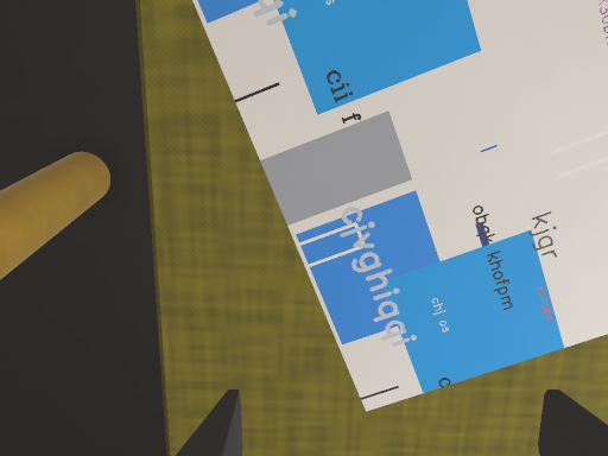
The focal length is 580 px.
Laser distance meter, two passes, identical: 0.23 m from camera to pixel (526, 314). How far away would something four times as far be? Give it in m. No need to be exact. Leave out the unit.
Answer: 0.92
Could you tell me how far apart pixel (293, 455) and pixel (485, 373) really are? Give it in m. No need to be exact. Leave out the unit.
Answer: 0.09
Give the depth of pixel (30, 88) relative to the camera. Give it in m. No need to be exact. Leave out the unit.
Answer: 0.98
